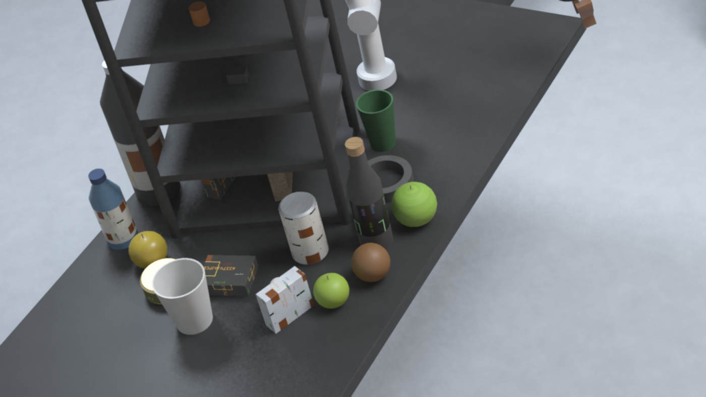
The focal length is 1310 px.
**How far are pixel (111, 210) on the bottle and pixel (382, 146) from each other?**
Looks like 0.52 metres.

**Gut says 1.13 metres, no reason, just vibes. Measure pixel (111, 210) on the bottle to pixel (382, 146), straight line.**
Estimated: 0.52 metres.

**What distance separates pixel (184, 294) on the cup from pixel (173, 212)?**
That's roughly 0.19 metres.

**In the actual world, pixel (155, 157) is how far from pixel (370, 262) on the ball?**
About 0.49 metres.

